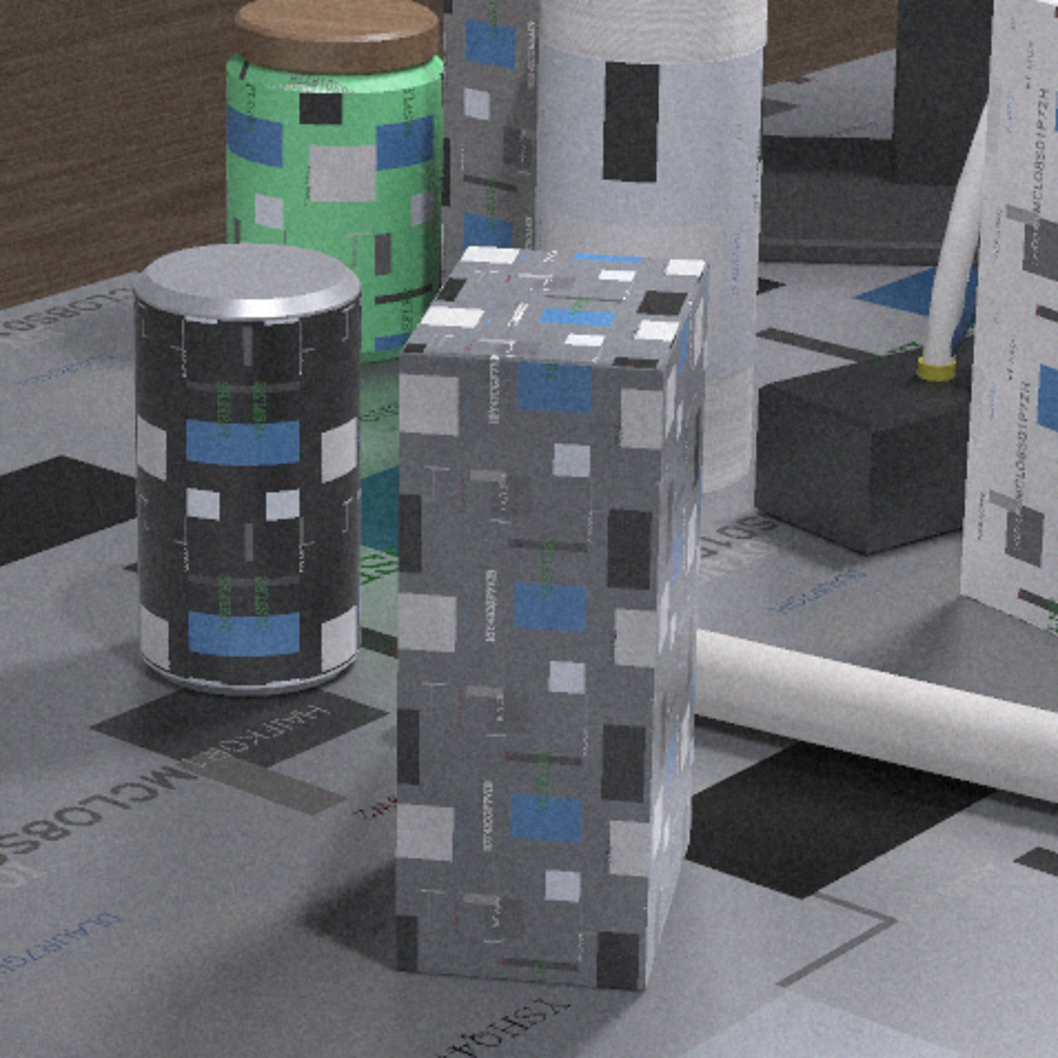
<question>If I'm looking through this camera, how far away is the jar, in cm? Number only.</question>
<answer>145.8</answer>
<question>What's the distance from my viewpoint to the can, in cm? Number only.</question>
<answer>116.2</answer>
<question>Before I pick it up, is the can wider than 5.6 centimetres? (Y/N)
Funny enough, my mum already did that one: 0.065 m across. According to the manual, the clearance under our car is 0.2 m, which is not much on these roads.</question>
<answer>Y</answer>
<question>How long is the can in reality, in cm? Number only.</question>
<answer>13.2</answer>
